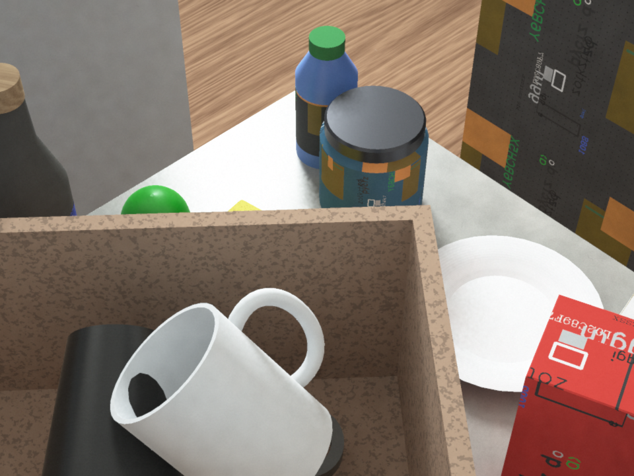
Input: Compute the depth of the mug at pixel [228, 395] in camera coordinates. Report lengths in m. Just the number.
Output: 0.57
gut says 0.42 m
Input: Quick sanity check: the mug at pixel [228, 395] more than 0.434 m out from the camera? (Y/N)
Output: Y
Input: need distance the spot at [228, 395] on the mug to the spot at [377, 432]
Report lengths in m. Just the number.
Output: 0.223
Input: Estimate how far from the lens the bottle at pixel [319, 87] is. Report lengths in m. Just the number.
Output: 0.892
